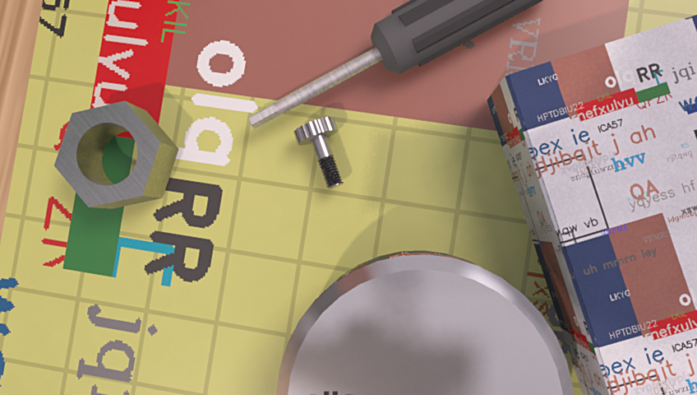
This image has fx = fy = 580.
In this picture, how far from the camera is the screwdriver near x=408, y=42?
18.5 cm
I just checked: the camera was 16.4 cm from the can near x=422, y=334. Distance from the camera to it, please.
16.4 cm
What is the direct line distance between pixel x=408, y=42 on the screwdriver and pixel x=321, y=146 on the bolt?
4.4 cm
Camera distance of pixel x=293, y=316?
20.2 cm
